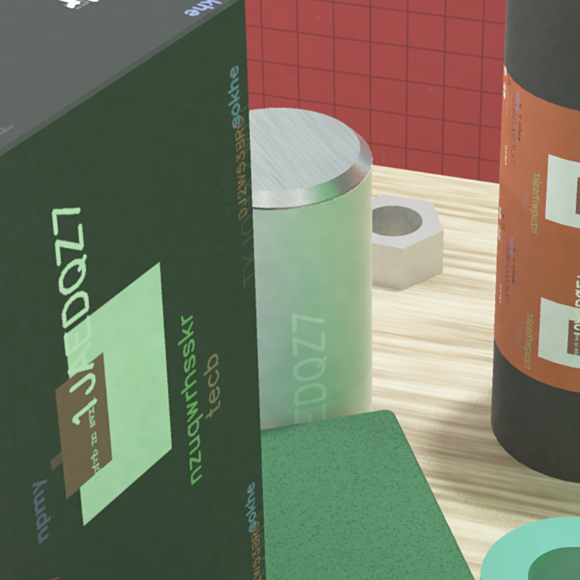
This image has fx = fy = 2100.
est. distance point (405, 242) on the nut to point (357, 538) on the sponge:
20.1 cm
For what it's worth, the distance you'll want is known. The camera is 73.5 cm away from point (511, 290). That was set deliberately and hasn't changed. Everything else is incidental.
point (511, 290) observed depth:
73.5 cm
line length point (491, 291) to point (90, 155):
45.9 cm
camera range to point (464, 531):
73.5 cm
